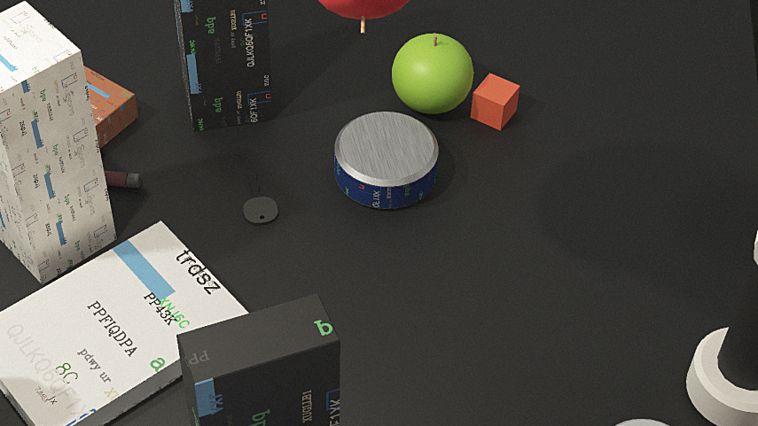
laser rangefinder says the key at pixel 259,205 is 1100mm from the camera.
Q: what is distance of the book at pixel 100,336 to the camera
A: approximately 987mm
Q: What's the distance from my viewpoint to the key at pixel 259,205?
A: 1100mm
